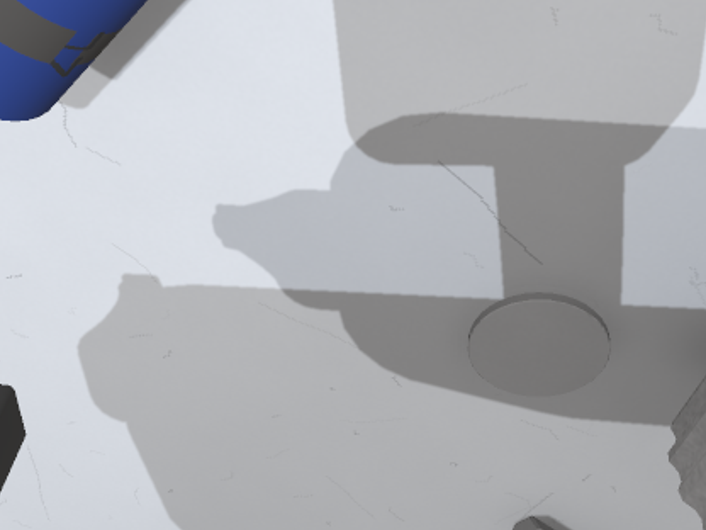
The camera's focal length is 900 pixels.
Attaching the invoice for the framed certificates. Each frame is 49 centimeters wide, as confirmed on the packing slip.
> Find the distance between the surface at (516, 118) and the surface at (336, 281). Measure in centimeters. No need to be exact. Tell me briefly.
Around 4 centimeters.
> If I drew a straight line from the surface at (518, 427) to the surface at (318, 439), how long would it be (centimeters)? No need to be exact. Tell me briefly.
About 4 centimeters apart.
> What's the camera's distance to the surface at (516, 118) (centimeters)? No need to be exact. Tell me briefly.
Maybe 12 centimeters.
